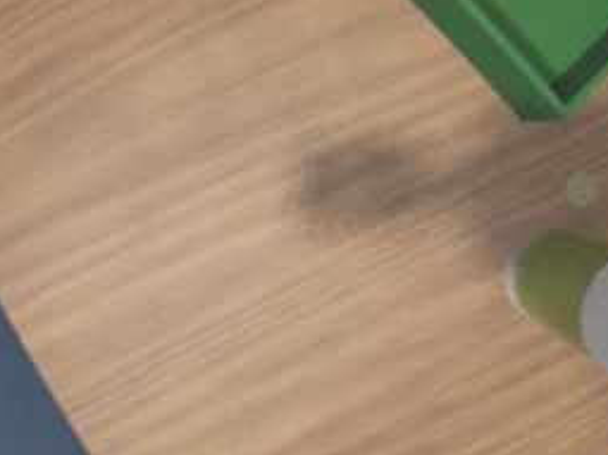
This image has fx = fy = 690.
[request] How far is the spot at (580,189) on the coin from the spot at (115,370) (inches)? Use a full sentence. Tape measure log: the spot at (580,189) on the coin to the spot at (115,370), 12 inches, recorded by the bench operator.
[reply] Between the spot at (580,189) on the coin and the spot at (115,370), the distance is 12 inches.
